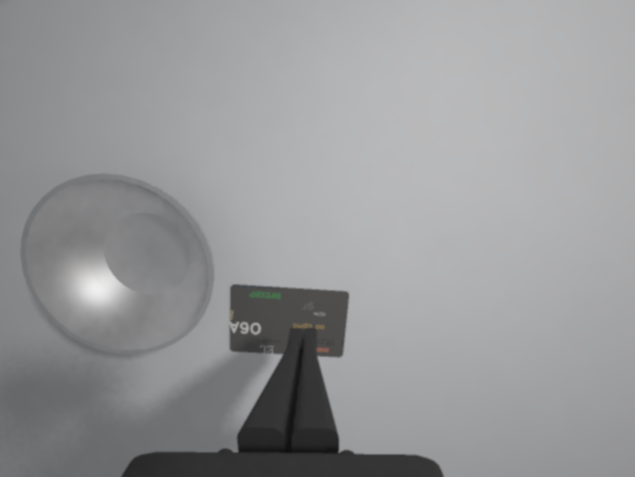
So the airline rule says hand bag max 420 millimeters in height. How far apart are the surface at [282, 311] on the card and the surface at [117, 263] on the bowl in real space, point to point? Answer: Approximately 118 millimeters
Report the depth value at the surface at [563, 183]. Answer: Approximately 206 millimeters
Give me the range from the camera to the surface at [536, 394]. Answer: Approximately 244 millimeters
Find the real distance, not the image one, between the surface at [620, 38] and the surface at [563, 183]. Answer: Approximately 90 millimeters
